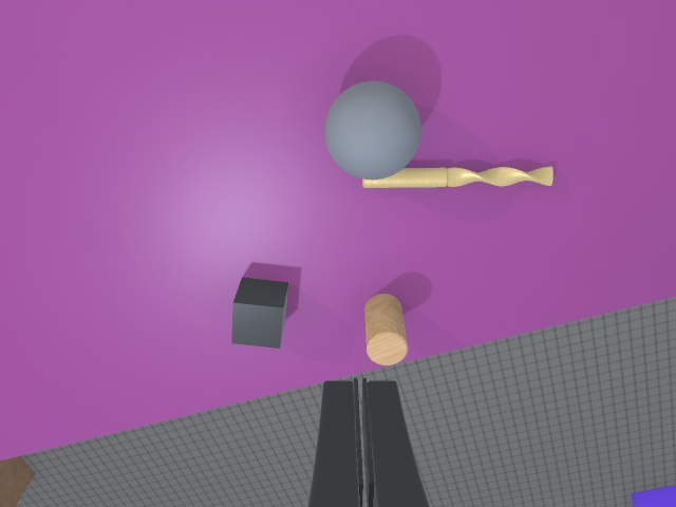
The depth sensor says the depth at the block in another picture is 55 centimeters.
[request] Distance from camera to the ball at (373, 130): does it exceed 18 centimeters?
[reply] yes
